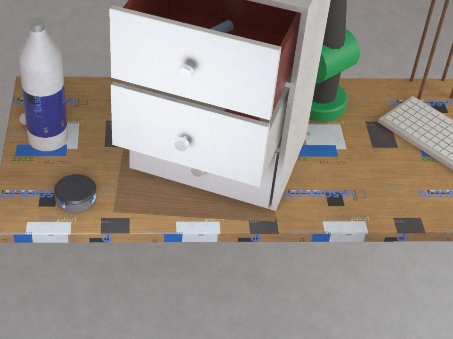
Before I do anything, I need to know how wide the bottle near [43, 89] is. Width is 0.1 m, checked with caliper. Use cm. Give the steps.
Physical span = 10.0 cm (given)
No estimate is needed, so the answer is 10.0 cm.
